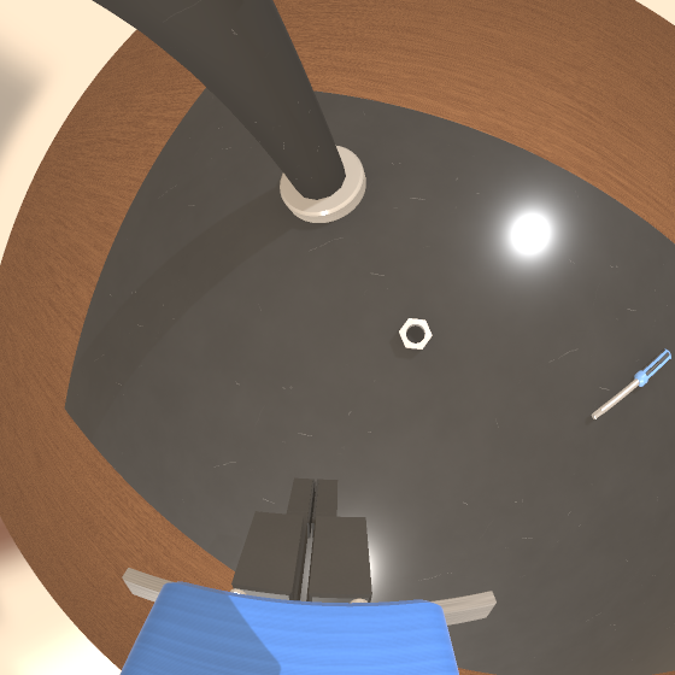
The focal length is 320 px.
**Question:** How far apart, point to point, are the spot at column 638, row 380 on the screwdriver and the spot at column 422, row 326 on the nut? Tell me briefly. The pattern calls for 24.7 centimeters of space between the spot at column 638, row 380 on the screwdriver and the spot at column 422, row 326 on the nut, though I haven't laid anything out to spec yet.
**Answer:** 23.9 centimeters

